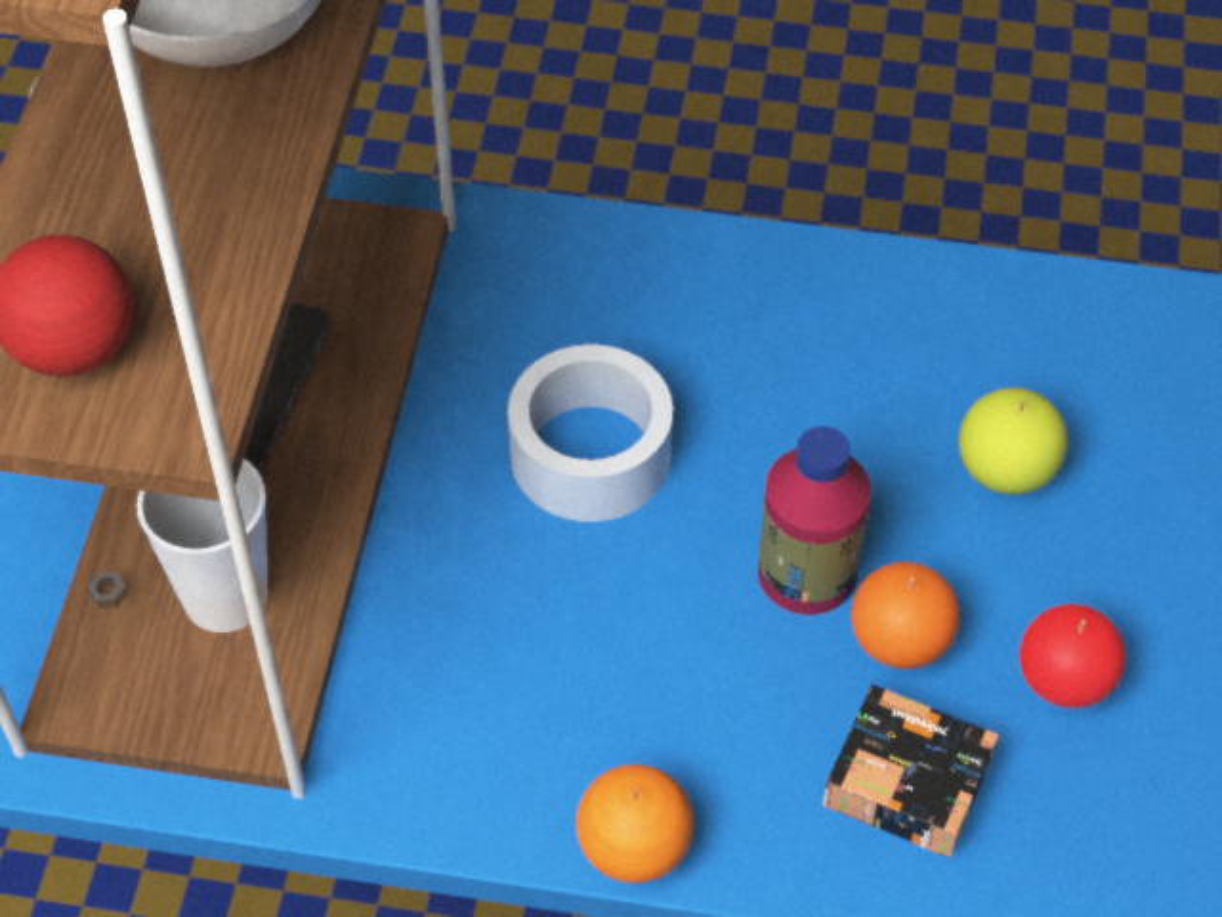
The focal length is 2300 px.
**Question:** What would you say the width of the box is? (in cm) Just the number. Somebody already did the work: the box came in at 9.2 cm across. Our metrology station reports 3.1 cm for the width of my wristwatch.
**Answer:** 9.2

